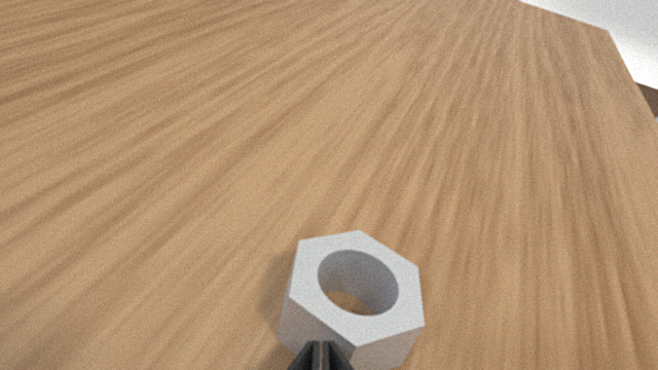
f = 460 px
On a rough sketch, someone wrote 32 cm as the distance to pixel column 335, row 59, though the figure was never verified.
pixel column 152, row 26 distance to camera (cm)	29.4
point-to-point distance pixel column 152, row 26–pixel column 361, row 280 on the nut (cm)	23
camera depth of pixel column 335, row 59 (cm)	32.2
